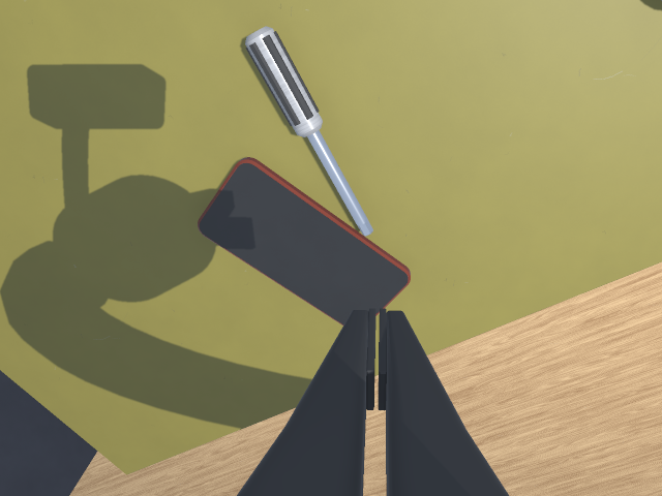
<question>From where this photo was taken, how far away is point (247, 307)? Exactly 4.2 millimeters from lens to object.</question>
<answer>That 4.2 millimeters doesn't fit this picture. I'd estimate 430 millimeters.</answer>
